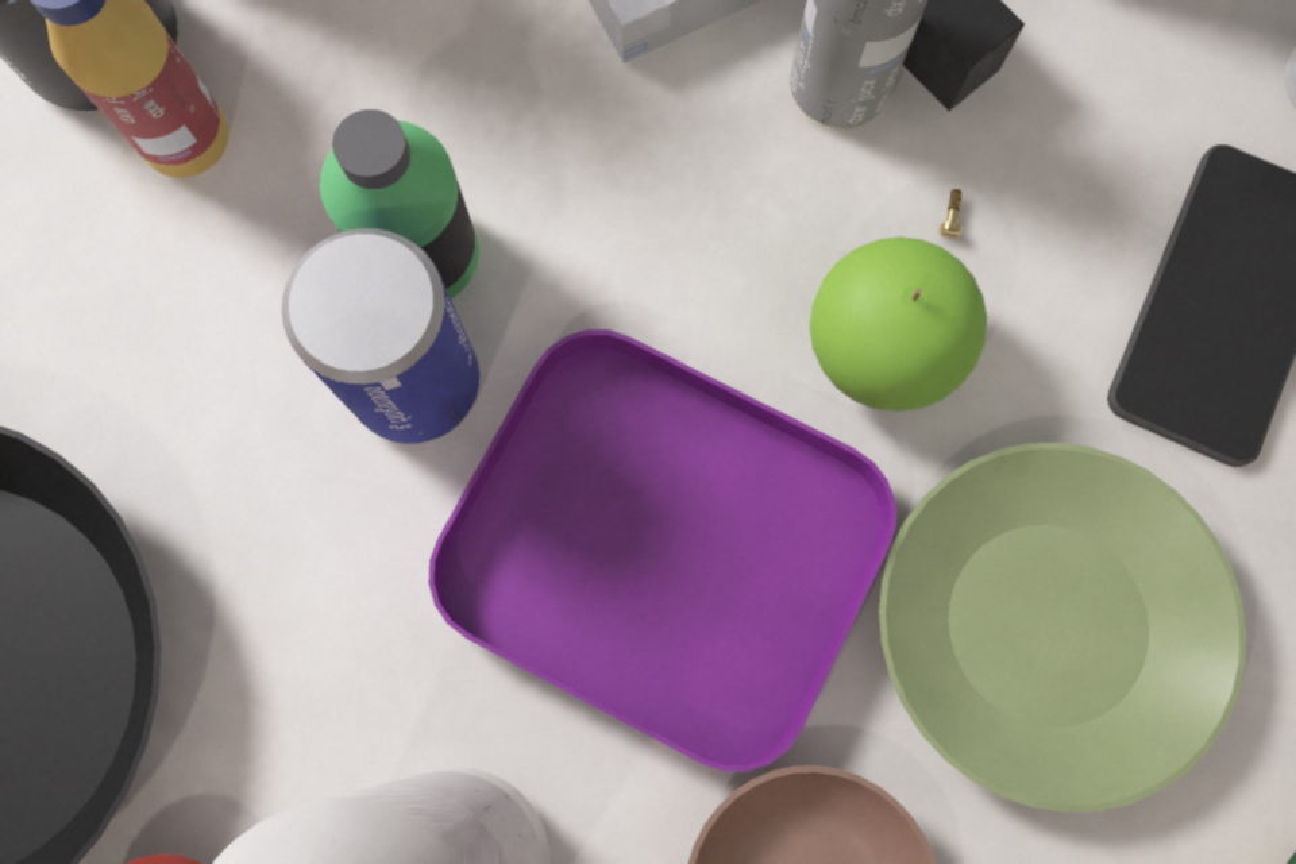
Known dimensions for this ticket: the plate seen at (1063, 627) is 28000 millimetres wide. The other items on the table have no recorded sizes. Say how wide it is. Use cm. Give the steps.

28000 millimetres can't be right, so I'll go by the picture.
Depth ~ 57.3 cm
Endpoints: (928, 493), (1196, 761)
Size in the image = sqrt((1196 - 928)**2 + (761 - 493)**2) = 379 px
Focal length ~ 1250 px
True size = depth * size in the image / focal length = 57.3 * 379 / 1250 = 17.4 cm
